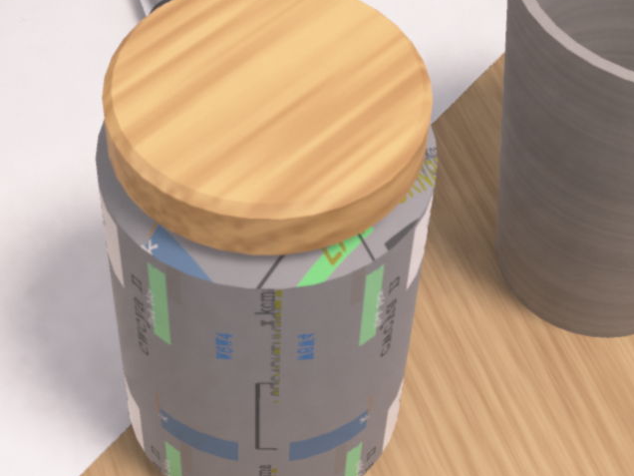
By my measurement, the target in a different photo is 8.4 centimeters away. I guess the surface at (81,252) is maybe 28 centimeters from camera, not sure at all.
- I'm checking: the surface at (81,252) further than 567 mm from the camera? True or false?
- false
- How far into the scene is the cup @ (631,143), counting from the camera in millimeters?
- About 301 mm.
